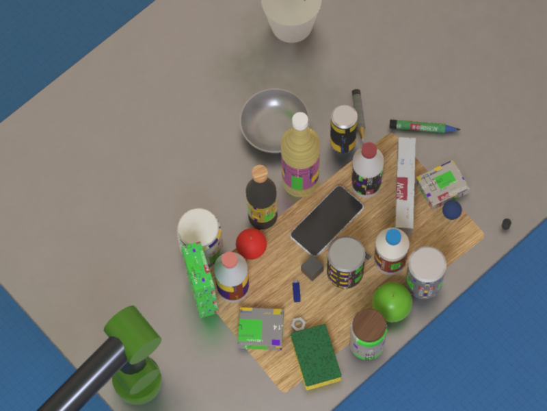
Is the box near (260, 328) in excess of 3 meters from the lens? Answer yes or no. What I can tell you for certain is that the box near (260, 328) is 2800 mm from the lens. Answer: No
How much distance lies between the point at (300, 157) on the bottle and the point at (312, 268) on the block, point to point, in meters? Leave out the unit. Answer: 0.21
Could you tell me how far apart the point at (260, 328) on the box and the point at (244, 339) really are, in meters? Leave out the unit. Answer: 0.03
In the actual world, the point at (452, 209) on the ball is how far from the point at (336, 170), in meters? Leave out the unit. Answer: 0.23
